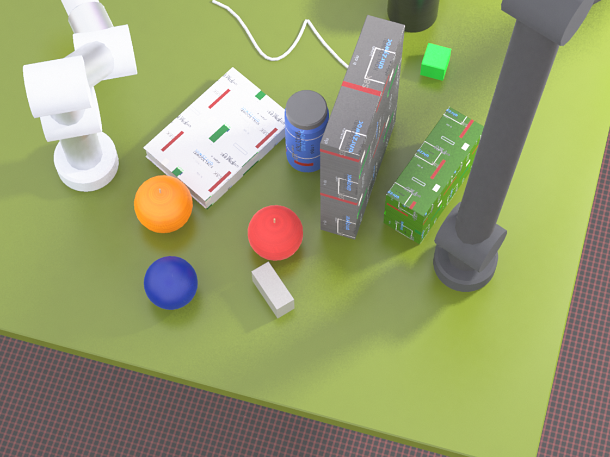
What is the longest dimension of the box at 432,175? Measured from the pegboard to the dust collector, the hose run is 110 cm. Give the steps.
Depth ≈ 194.5 cm
Edges: (395, 229), (472, 119)
Apparent span = √((472 − 395)² + (229 − 119)²) = 134 px
Focal length ≈ 1360 px
Real span = depth × apparent span / focal length = 194.5 × 134 / 1360 = 19.2 cm
